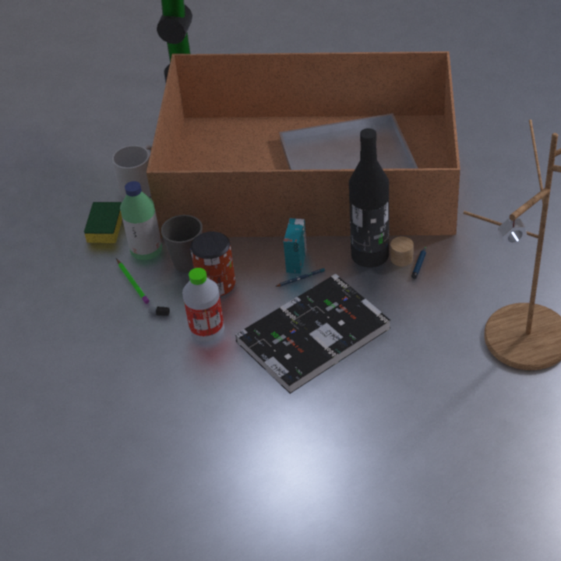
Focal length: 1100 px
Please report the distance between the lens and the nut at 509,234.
1.7 m.
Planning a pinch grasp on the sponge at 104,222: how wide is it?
0.07 m.
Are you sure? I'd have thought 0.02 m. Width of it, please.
0.07 m.
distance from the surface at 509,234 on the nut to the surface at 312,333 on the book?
0.47 m.
